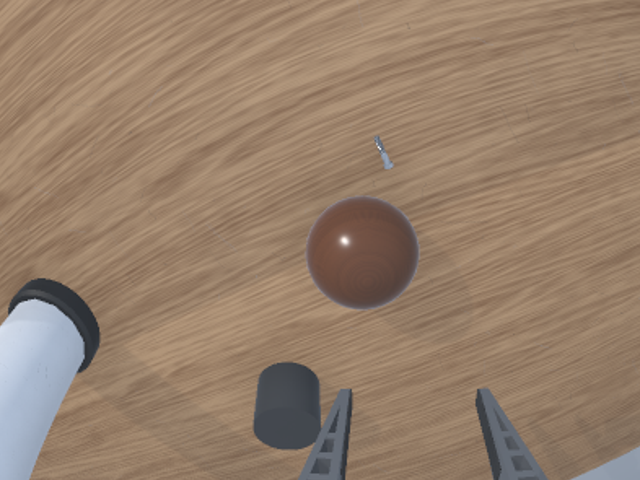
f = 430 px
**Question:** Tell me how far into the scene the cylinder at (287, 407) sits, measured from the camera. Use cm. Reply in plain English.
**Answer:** 30.3cm from the camera.

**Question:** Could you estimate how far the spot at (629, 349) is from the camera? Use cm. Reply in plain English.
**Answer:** The spot at (629, 349) sits about 35.2cm away.

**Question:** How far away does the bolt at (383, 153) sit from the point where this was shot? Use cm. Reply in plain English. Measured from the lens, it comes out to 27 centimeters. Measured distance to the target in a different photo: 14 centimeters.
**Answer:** According to the information above, 27cm.

